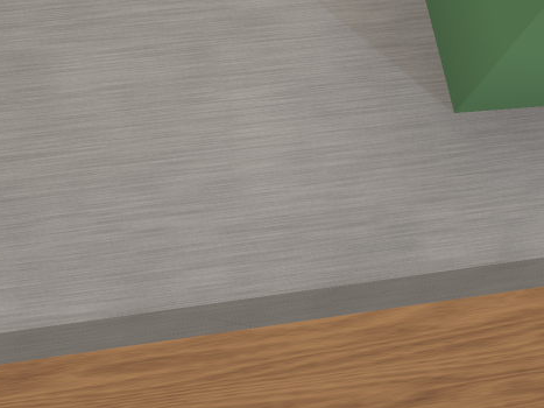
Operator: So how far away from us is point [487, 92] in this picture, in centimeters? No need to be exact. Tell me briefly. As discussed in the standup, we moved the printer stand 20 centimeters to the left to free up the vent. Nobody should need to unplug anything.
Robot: Depth: 69 centimeters.
